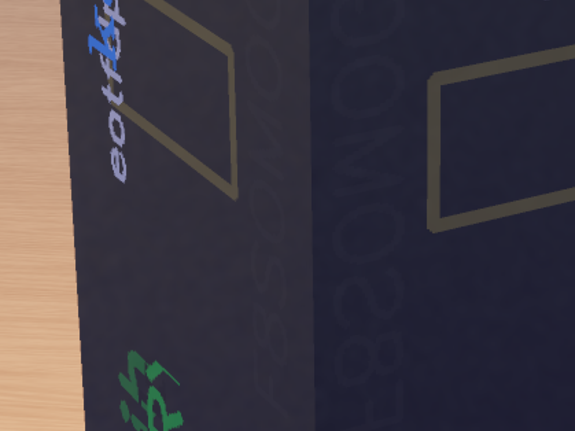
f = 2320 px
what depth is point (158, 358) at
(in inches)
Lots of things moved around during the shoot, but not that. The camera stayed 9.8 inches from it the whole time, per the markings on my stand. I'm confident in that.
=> 9.8 inches
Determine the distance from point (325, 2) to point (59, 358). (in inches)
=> 68.2 inches
